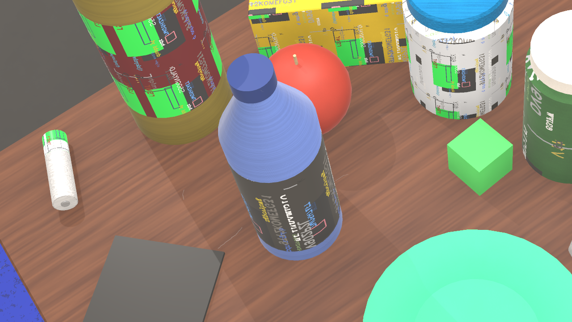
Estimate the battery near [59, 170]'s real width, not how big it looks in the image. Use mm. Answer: Roughly 20 millimeters
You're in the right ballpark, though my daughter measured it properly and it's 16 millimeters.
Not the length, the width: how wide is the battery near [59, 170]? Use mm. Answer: 16 millimeters
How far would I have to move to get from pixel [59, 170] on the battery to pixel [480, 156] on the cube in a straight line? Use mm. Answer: Roughly 269 millimeters
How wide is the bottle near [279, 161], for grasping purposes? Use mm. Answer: Roughly 52 millimeters
